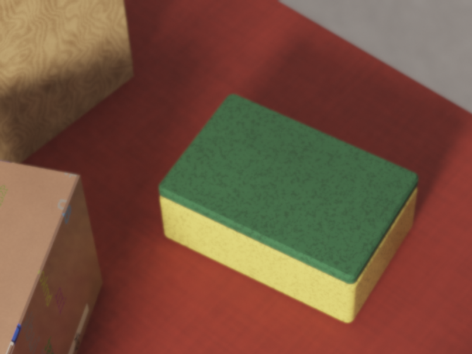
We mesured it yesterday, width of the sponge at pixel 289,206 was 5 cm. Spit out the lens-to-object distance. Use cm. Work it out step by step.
True size ≈ 5.0 cm, as given
Endpoints: (251, 276), (320, 131)
Size in pixels = √((320 - 251)² + (276 - 131)²) = 161 px
Focal length ≈ 1350 px
Distance from the camera = focal length × true size / size in pixels = 1350 × 5.0 / 161 = 41.9 cm
